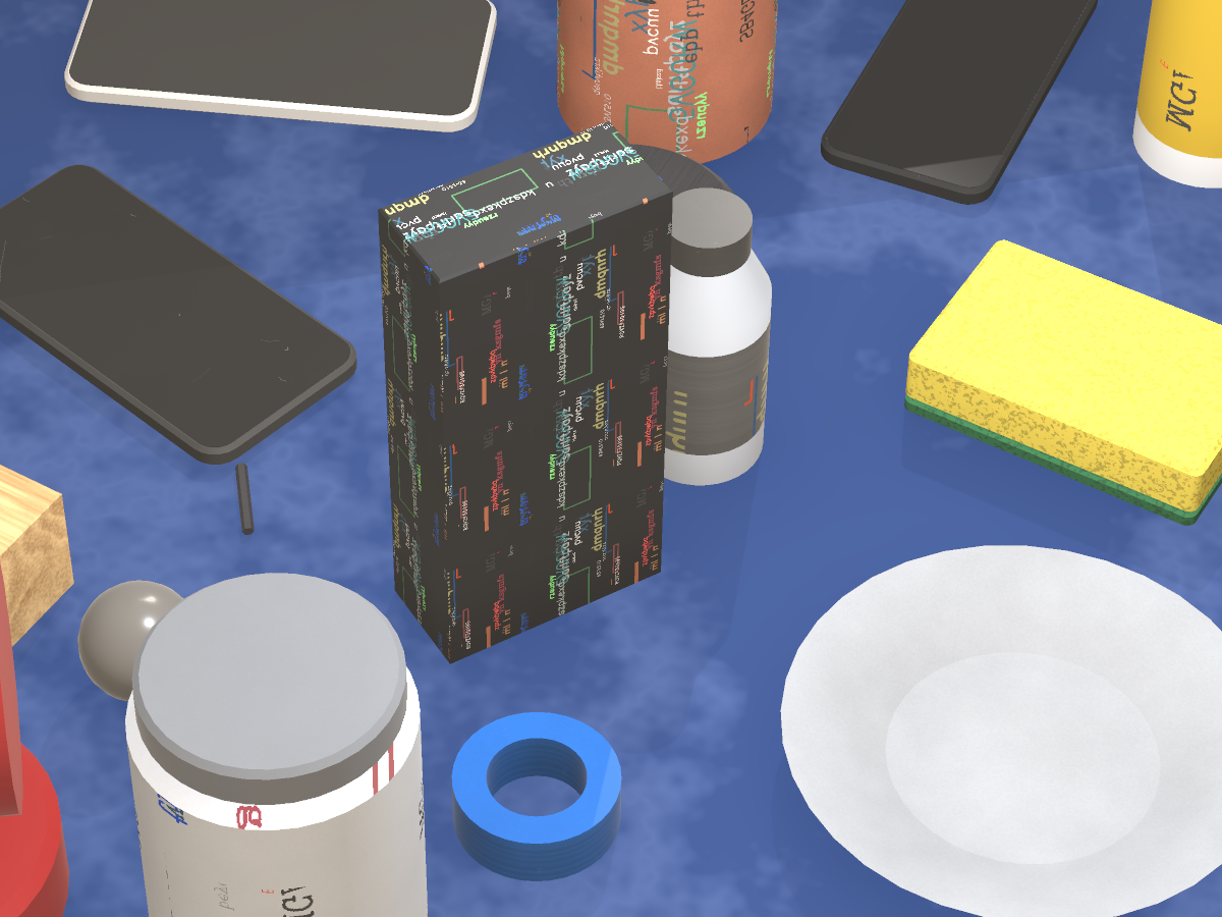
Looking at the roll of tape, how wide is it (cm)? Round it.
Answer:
5
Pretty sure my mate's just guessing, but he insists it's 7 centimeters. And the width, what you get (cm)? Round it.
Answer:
5
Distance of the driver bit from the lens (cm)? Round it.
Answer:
128
